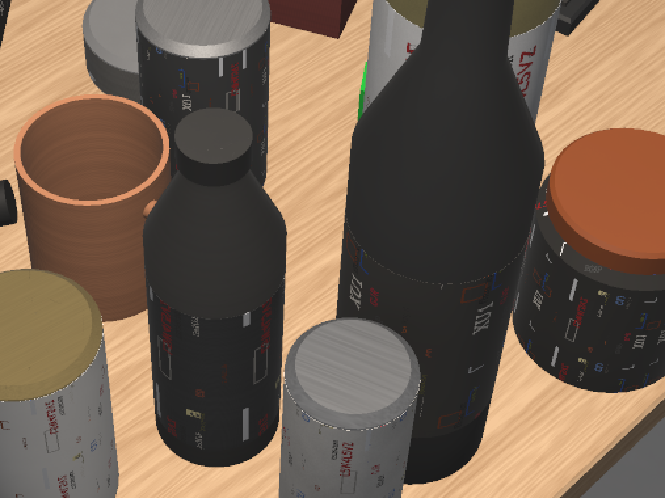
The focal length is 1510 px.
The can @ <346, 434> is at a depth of 57.4 centimeters.
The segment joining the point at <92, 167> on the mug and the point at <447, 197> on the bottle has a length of 27.1 centimeters.
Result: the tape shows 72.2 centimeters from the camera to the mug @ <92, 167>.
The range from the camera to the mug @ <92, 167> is 72.2 centimeters.
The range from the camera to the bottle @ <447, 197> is 52.3 centimeters.
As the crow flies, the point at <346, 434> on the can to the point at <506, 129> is 12.1 centimeters.
